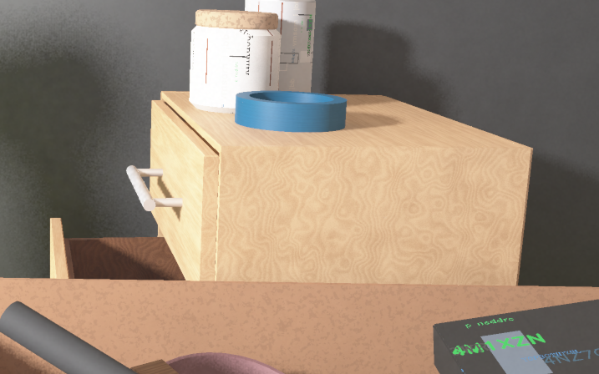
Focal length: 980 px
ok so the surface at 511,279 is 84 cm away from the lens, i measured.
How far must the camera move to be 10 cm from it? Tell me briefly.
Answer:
That would be 74 cm.
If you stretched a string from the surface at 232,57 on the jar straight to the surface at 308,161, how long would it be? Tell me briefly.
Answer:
It comes to 19.5 cm.
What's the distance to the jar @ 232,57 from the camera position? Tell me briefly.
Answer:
It's 92.2 cm away.
